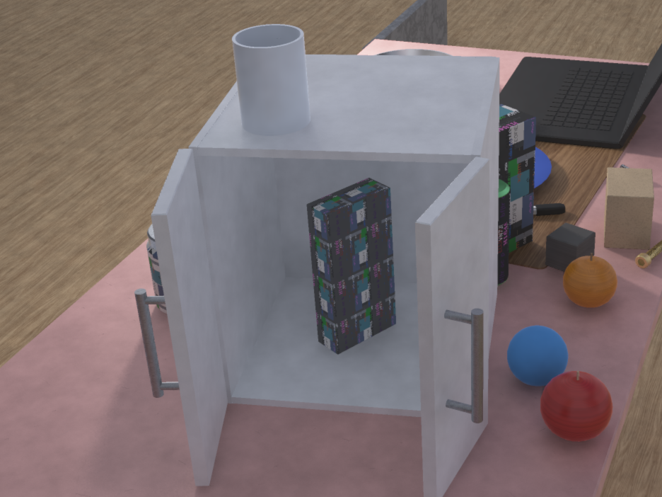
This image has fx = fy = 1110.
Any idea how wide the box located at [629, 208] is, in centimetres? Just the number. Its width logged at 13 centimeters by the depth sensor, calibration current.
13
